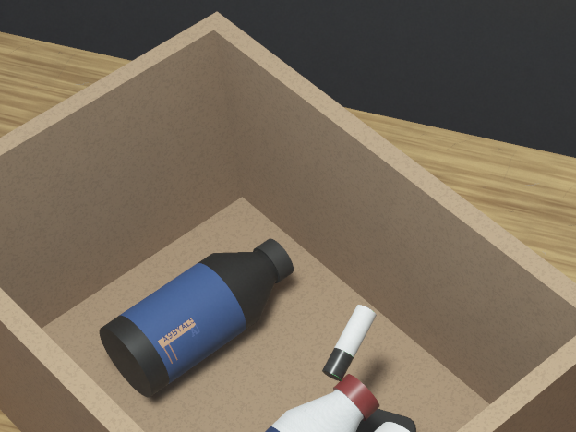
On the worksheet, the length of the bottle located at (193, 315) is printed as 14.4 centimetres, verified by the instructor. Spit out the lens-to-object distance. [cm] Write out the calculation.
Physical span = 14.4 cm, as given
Endpoints: (117, 367), (286, 252)
Span in pixels = √((286 - 117)² + (367 - 252)²) = 204 px
Focal length ≈ 1460 px
Distance from the camera = focal length × physical span / span in pixels = 1460 × 14.4 / 204 = 103.1 cm
